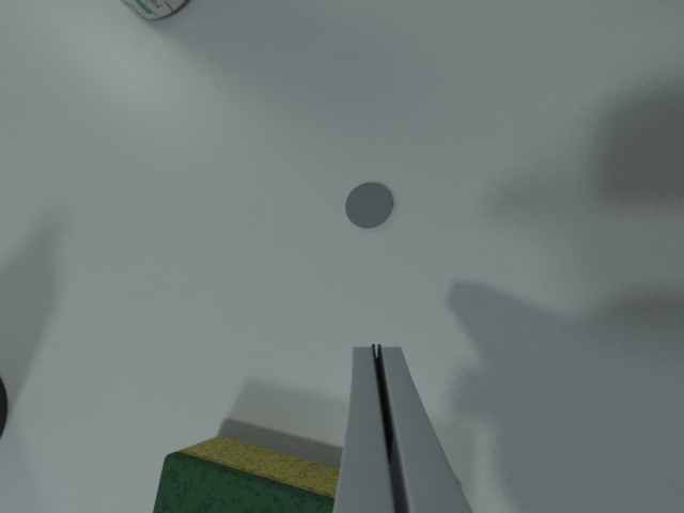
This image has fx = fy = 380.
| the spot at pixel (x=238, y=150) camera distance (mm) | 241 |
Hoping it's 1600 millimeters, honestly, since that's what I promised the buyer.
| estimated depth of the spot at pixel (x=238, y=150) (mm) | 241 |
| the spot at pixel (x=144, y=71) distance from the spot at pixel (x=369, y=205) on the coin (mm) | 208 |
